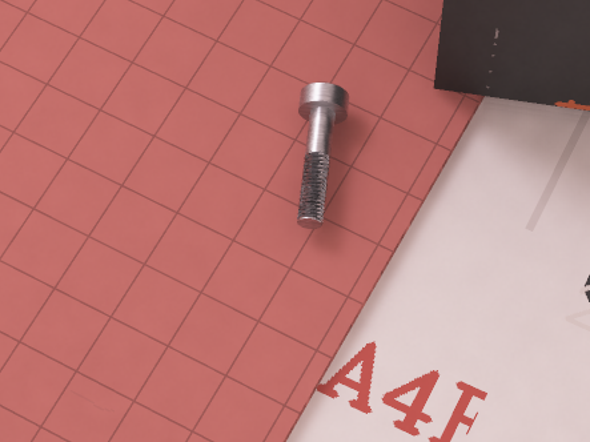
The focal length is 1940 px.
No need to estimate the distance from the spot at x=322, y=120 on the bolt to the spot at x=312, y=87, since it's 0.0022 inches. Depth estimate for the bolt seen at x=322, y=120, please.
approx. 17.4 inches
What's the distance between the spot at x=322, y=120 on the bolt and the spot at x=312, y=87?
About 0.3 inches, going by the photo. Is 0.0022 inches a typo?
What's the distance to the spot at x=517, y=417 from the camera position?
approx. 16.6 inches
